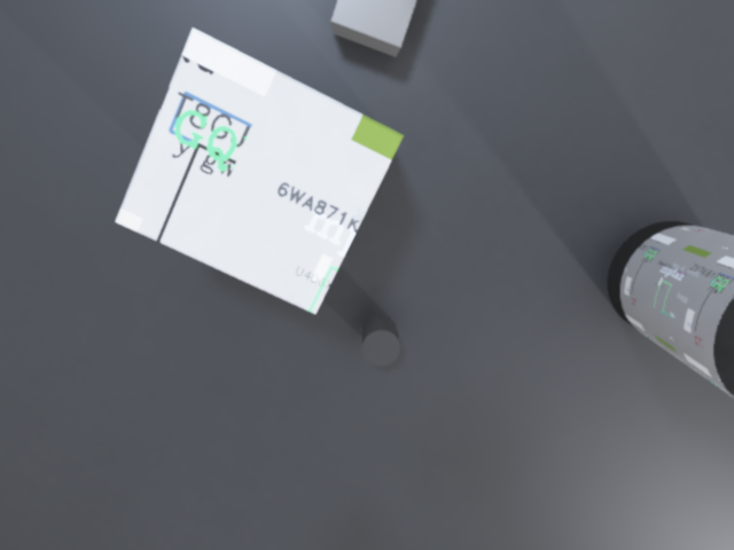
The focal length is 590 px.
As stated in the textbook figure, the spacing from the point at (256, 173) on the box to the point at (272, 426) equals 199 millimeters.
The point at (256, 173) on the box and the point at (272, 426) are 199 millimeters apart.
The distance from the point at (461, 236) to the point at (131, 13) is 218 millimeters.
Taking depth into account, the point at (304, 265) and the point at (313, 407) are 160 millimeters apart.
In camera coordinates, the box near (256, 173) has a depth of 227 millimeters.
